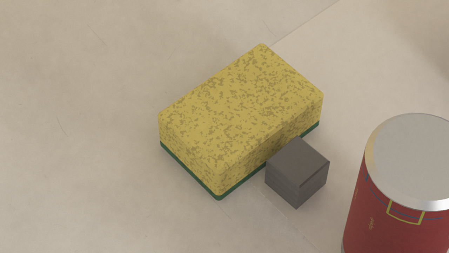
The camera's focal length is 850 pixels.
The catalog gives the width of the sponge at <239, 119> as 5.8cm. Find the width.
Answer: 5.8cm
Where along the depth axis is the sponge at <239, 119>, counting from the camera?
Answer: 47.9cm
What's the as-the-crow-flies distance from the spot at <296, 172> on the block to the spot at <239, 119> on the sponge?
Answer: 4.4cm
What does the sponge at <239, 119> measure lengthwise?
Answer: 8.8cm
